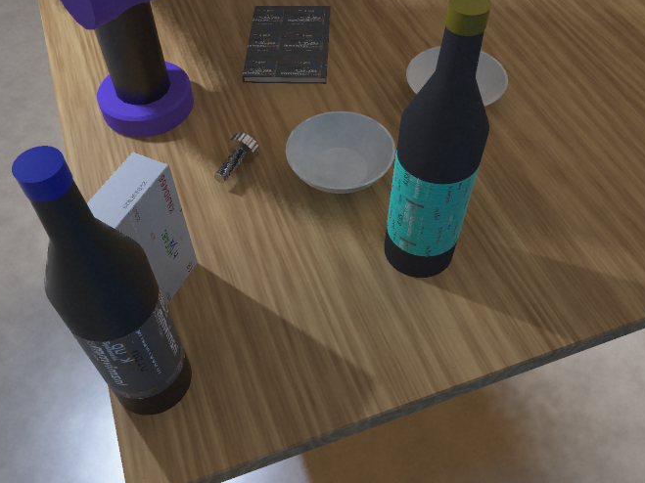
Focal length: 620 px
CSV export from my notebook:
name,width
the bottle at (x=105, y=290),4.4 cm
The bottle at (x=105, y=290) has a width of 4.4 cm.
